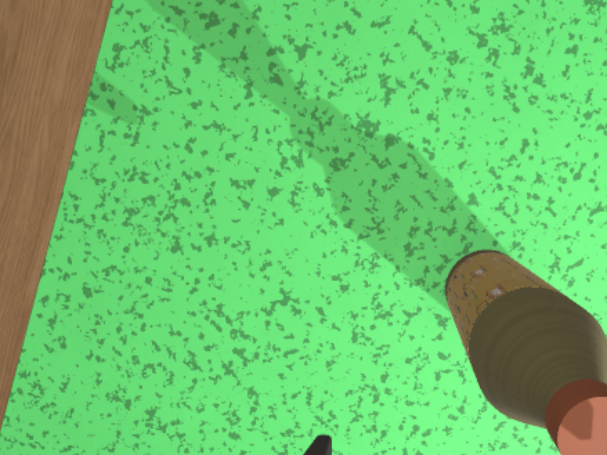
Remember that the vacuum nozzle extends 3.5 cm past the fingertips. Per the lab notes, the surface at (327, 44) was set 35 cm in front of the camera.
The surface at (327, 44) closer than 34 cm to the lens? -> no
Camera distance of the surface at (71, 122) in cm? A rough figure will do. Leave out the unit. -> 127
